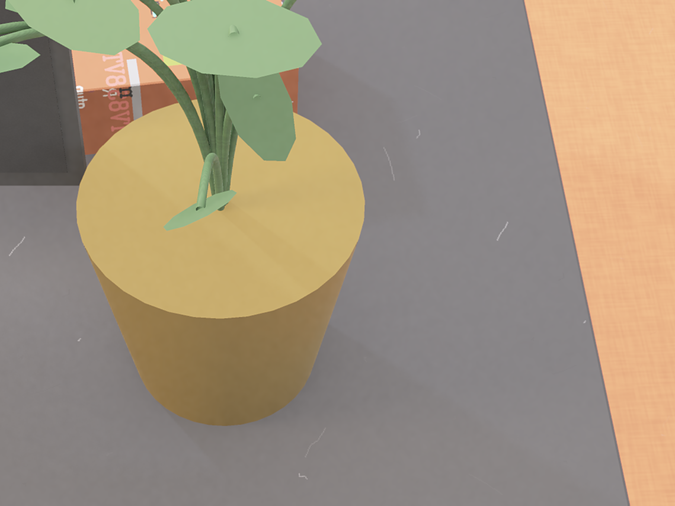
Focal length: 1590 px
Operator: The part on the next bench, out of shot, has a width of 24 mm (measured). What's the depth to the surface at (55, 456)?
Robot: The depth is 837 mm.
